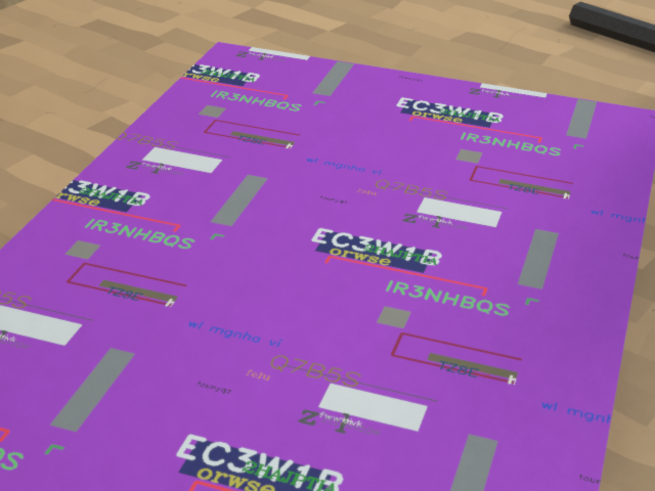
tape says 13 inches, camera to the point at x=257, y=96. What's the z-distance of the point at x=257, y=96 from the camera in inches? 13
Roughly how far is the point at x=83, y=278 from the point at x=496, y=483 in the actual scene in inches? 4.2
